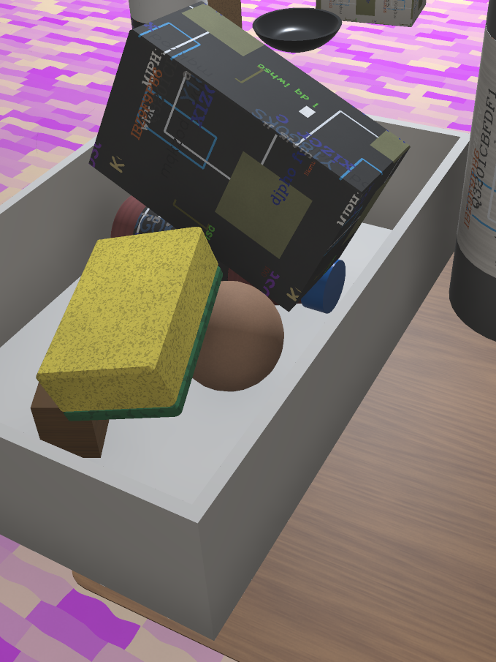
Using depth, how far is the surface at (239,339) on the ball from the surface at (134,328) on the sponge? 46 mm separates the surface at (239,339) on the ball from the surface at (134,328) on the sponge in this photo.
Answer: 46 mm
